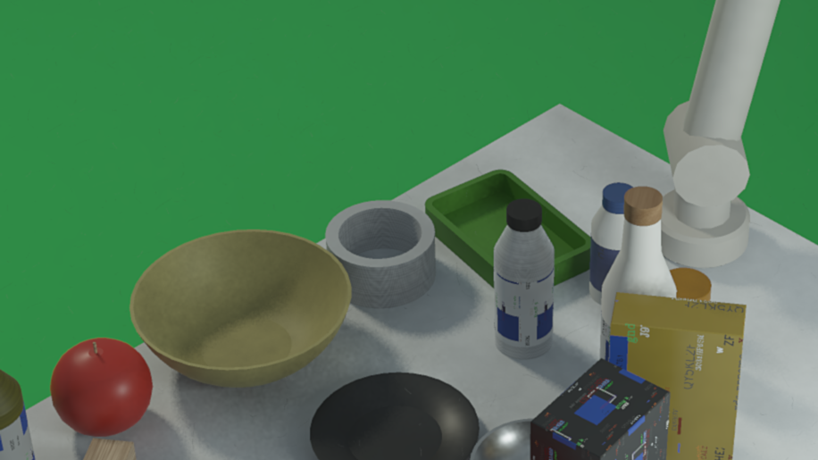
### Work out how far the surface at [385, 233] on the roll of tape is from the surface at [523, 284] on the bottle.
0.21 m

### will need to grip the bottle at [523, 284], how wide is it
0.05 m

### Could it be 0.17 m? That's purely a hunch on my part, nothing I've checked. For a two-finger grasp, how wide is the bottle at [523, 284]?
0.05 m

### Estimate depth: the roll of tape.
1.87 m

